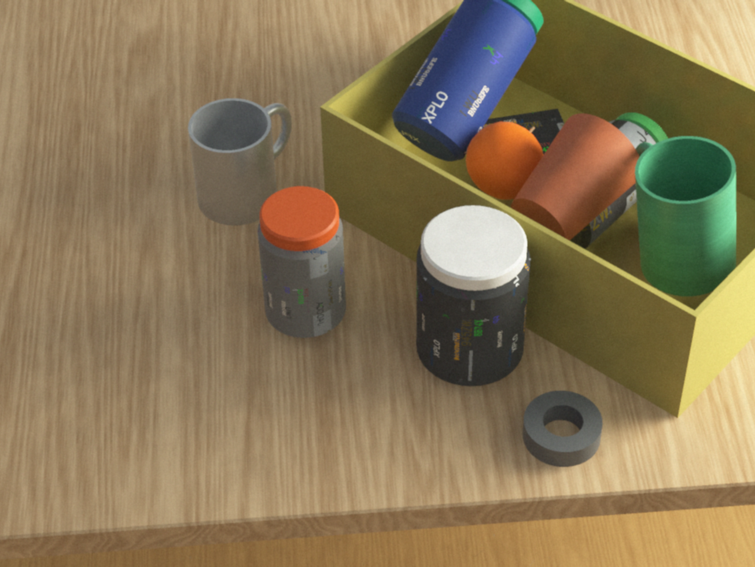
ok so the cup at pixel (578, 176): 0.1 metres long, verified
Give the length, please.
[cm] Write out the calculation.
Actual size = 10.0 cm (your figure)
No estimate is needed, so the answer is 10.0 cm.
